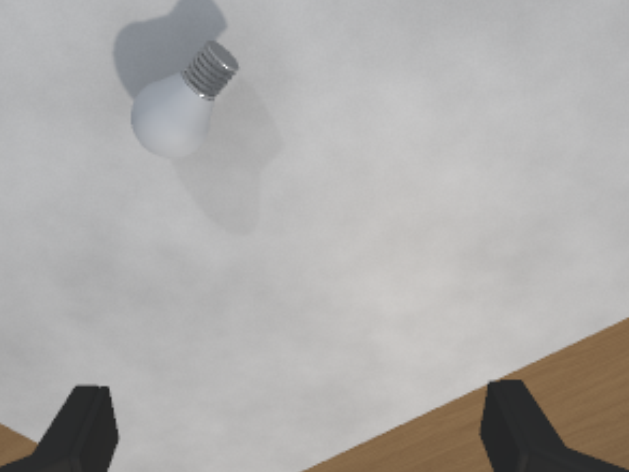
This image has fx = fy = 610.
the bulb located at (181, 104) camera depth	20 centimetres
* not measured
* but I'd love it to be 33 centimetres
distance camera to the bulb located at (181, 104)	20 centimetres
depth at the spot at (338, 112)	23 centimetres
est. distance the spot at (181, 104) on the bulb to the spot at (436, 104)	10 centimetres
